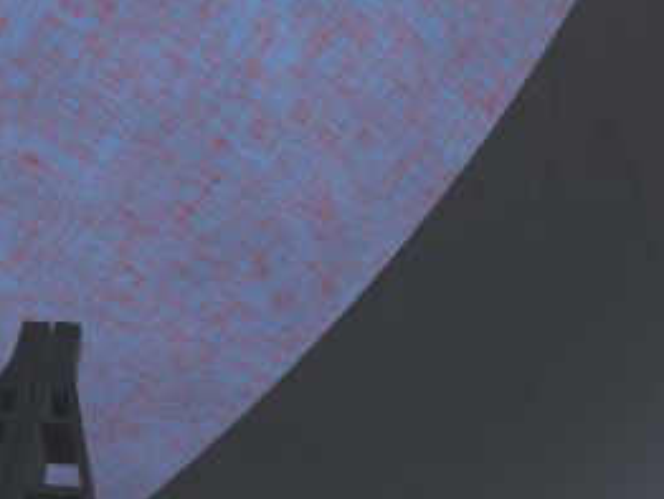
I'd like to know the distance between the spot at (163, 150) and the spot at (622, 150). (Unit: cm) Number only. 138
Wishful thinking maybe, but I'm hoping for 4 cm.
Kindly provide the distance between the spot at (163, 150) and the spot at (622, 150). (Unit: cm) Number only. 138
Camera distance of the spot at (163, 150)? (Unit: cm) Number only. 25
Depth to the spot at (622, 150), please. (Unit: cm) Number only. 133
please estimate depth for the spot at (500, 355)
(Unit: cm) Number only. 156
